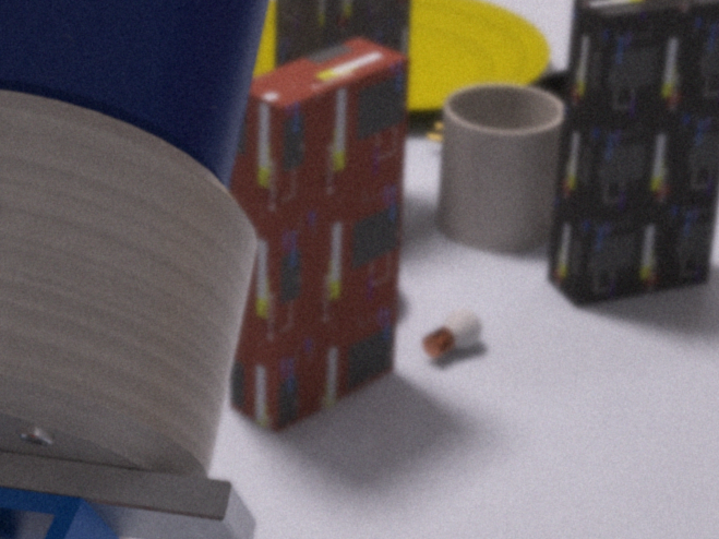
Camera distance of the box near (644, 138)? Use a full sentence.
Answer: The depth of the box near (644, 138) is 1.107 m.
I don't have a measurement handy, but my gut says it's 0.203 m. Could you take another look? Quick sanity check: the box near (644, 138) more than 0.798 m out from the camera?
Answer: yes
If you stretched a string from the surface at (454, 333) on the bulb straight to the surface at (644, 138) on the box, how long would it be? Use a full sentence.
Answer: The straight-line distance between the surface at (454, 333) on the bulb and the surface at (644, 138) on the box is 0.158 m.
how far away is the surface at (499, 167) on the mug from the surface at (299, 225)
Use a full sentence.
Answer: The distance from the surface at (499, 167) on the mug to the surface at (299, 225) is 0.241 m.
